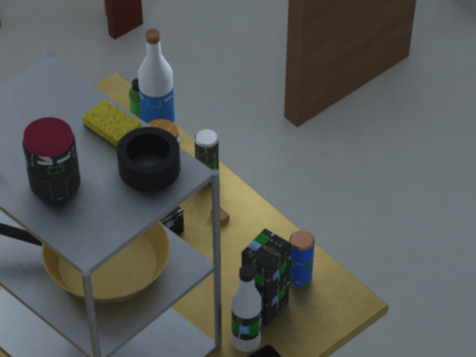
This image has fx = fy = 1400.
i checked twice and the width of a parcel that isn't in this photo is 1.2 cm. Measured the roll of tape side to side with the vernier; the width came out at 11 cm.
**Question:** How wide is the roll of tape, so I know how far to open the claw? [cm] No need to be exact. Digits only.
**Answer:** 11

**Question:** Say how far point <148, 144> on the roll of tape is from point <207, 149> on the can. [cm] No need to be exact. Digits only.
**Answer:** 61

